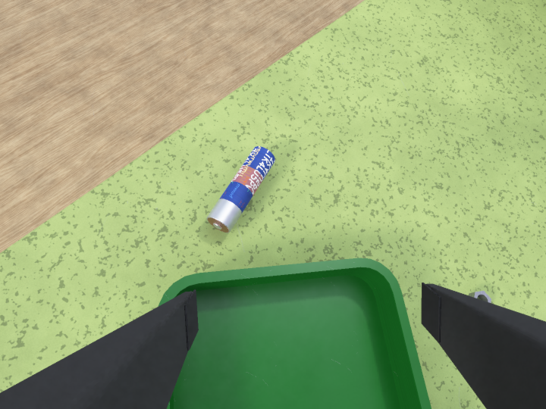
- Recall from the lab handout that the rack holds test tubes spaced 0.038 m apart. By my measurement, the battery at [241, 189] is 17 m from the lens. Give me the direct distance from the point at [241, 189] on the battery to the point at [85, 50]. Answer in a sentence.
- That's roughly 1.08 m.
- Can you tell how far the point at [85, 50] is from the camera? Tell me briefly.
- Roughly 1.071 m.
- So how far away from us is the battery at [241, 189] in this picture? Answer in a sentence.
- 17 m can't be right. It looks like about 0.244 m.
